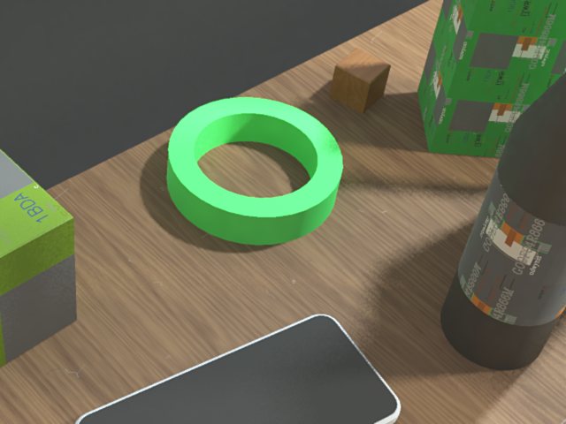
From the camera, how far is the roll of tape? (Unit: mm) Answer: 567
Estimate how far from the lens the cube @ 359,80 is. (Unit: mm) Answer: 663
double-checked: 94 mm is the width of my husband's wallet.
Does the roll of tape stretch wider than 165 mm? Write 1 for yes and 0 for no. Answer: 0
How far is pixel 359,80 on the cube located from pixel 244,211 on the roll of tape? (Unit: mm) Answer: 150
